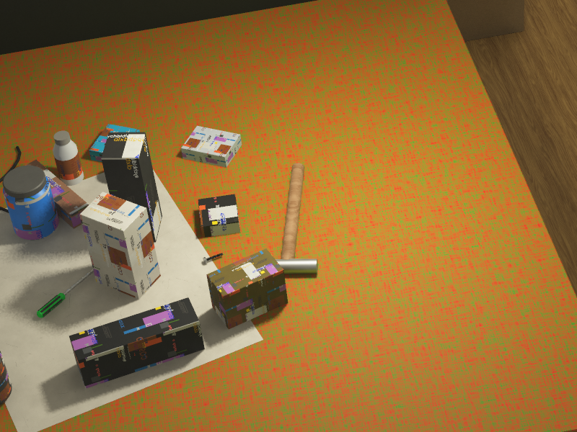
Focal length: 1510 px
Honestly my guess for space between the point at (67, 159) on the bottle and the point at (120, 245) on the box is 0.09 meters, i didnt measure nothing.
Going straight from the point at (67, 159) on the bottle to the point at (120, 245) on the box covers 0.36 meters.
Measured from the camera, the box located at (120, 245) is 2.62 meters away.
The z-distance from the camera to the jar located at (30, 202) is 2.78 meters.
